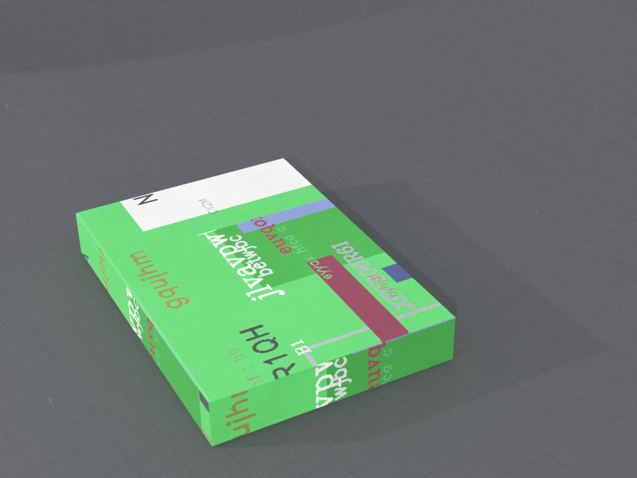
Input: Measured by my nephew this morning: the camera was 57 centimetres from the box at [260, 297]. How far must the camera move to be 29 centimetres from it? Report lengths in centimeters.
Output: 28 centimetres
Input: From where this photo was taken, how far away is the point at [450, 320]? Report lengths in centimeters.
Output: ~55.5 centimetres
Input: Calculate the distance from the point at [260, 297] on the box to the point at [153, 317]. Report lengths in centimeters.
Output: ~5.3 centimetres
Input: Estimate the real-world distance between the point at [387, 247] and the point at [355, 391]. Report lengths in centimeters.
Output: ~13 centimetres
